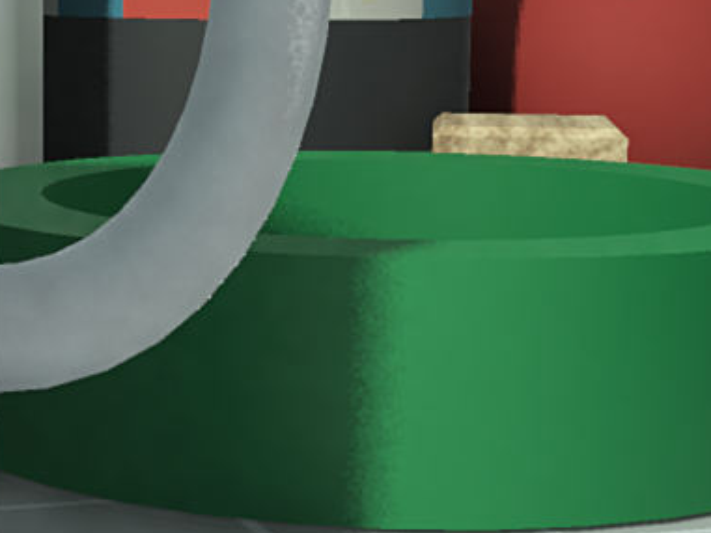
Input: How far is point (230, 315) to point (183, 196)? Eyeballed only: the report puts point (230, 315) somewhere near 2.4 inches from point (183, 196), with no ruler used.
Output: 0.9 inches
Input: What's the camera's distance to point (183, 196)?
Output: 6.7 inches
